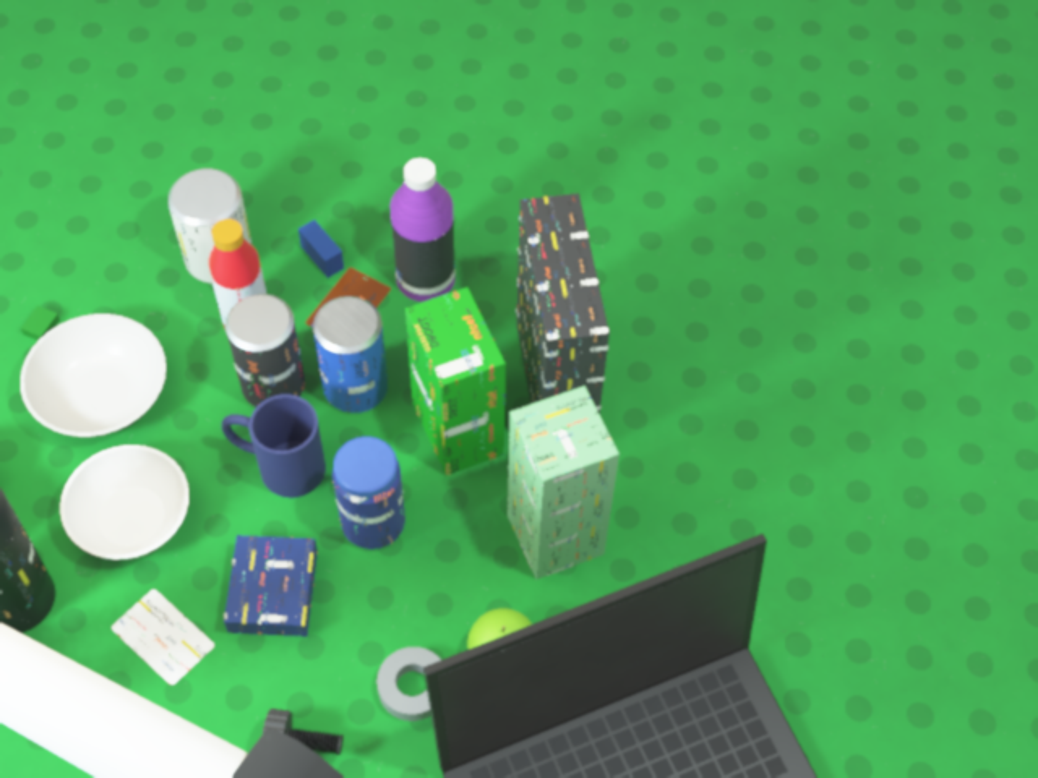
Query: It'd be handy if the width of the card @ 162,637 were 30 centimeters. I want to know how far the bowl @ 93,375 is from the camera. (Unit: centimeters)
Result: Approximately 163 centimeters
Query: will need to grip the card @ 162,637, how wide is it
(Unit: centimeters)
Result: Approximately 5 centimeters
